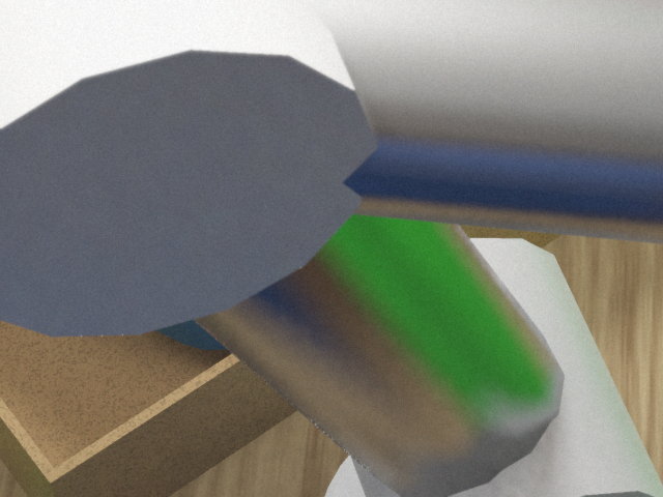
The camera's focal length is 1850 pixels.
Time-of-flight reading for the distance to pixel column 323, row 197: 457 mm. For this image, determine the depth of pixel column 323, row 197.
I'll go with the given 457 mm.

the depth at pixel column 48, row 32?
That's 404 mm.

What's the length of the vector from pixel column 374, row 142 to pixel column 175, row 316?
74 mm

